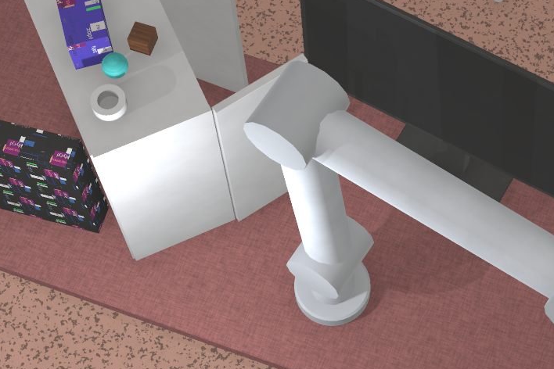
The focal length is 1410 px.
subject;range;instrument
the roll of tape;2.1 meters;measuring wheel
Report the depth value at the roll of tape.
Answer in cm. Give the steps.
Depth = 210.0 cm (from the question)
Answer: 210.0 cm
